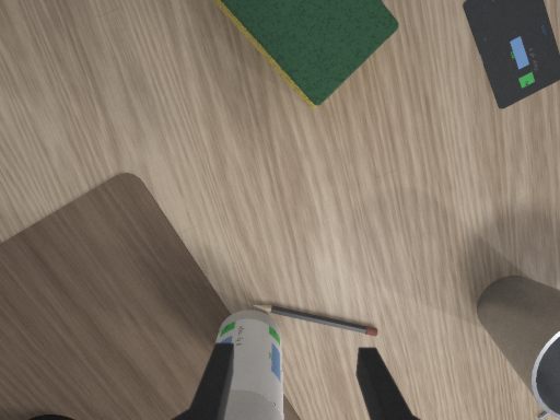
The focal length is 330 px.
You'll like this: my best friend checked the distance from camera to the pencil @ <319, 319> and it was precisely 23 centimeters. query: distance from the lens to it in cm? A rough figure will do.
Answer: I'll go with the given 23 centimeters.
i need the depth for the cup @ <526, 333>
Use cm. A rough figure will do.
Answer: 18 centimeters.
